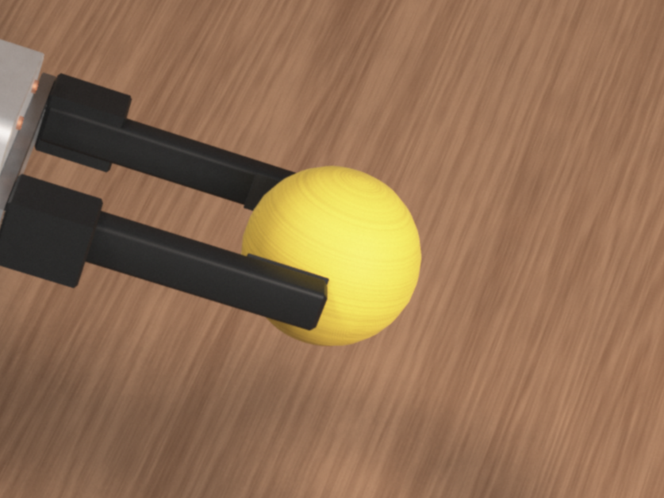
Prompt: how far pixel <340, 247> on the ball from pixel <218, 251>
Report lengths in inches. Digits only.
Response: 1.7

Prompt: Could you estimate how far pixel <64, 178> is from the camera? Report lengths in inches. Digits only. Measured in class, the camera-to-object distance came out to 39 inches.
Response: 39

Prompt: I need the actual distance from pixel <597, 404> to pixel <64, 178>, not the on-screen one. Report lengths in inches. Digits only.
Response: 12.7

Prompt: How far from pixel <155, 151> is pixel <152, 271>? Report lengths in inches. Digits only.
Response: 3.2

